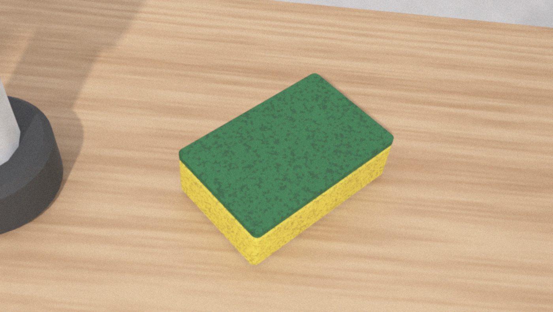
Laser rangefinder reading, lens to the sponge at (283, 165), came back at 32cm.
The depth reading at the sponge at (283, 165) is 32cm.
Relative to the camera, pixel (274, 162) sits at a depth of 32.1cm.
